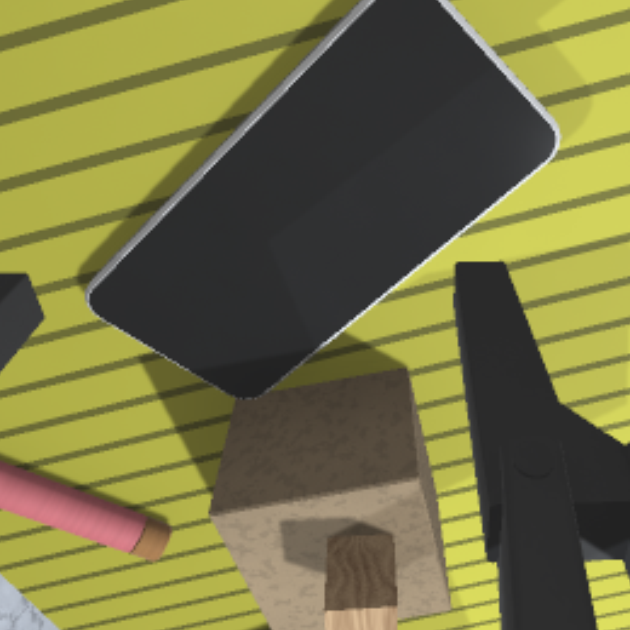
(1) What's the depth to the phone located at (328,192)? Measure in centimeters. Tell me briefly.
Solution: 18 cm or so.
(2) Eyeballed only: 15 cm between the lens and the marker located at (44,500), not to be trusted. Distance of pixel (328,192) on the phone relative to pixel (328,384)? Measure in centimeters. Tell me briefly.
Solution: approx 9 cm
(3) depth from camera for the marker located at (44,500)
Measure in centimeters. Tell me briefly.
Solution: 28 cm or so.
